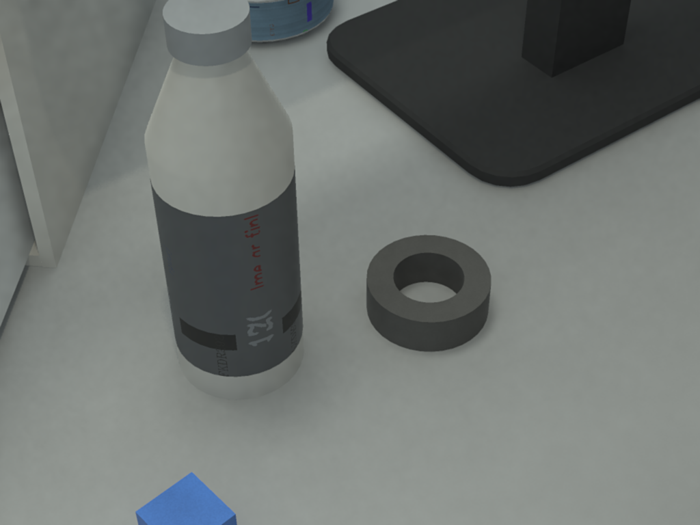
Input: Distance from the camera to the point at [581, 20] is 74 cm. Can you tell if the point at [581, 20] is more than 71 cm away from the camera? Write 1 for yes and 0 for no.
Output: 1
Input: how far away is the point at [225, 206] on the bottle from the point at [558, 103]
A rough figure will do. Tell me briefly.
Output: I get 30 cm.
